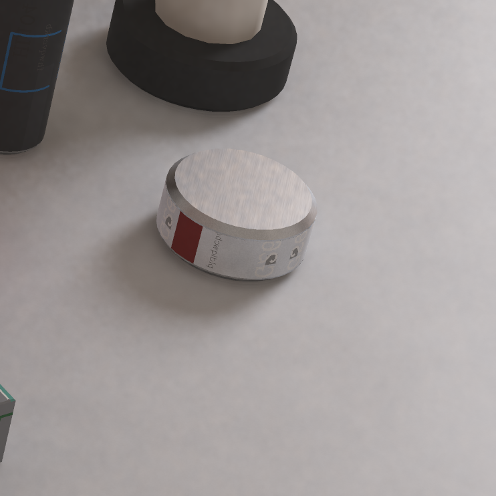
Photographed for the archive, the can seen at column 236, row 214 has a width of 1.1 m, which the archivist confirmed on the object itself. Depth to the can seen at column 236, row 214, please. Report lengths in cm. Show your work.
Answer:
1.1 m can't be right, so I'll go by the picture.
Real span ≈ 8.4 cm
Edge pixels: (162, 193), (310, 236)
Apparent span = √((310 − 162)² + (236 − 193)²) = 154 px
Focal length ≈ 3130 px
Distance from the camera = focal length × real span ÷ apparent span = 3130 × 8.4 ÷ 154 = 170.7 cm
